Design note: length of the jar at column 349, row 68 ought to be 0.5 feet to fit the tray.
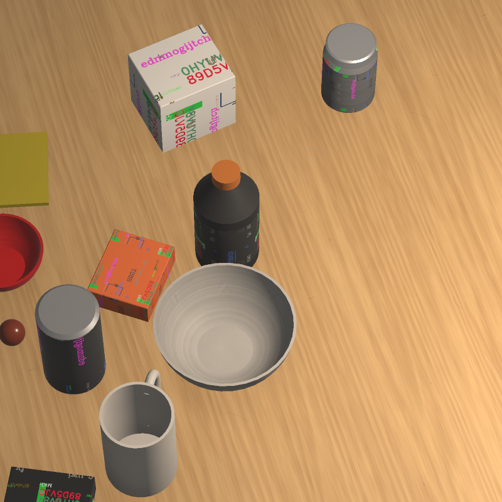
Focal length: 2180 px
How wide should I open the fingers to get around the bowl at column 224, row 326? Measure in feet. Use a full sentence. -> The bowl at column 224, row 326 has a width of 0.5 feet.
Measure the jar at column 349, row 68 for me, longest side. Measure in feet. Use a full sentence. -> Along its longest axis, the jar at column 349, row 68 measures 0.3 feet.
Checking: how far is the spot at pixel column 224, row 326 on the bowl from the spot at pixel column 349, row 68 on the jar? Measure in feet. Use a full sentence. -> The direct distance between the spot at pixel column 224, row 326 on the bowl and the spot at pixel column 349, row 68 on the jar works out to 1.1 feet.
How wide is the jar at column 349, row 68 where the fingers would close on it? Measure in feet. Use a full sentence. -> Edge to edge, the jar at column 349, row 68 spans 0.2 feet.
